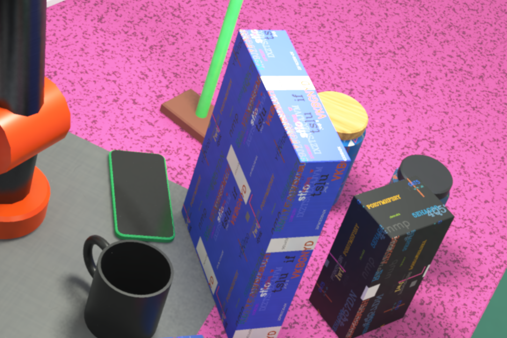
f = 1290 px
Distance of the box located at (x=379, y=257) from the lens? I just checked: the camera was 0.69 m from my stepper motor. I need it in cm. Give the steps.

Physical size ≈ 19.8 cm
Opposite edges: (337, 336), (418, 177)
Apparent size = √((418 - 337)² + (336 - 177)²) = 178 px
Depth = focal length · physical size / apparent size = 1290 · 19.8 / 178 = 143.5 cm
